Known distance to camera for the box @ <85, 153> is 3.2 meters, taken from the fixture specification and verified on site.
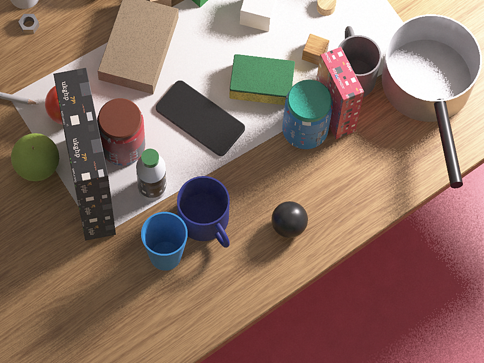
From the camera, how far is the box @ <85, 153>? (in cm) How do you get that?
Distance from the camera = 320.0 cm (from the question)
So the depth is 320.0 cm.
